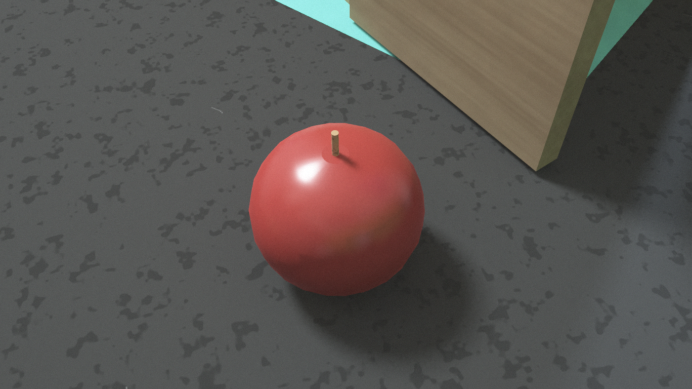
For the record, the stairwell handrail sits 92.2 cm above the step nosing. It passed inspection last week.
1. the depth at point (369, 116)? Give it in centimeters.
31.9 cm
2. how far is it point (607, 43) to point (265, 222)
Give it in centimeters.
24.2 cm
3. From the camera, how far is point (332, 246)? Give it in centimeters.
21.1 cm
